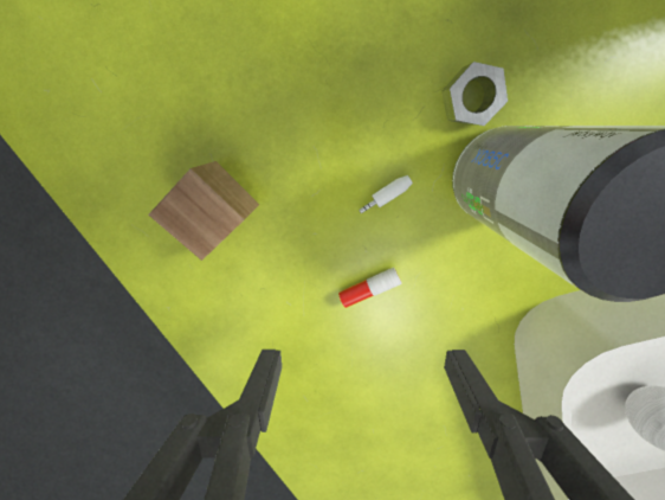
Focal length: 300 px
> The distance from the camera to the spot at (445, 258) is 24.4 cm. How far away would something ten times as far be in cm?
That comes to 244 cm.
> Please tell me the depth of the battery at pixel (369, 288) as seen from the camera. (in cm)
24 cm from the camera.
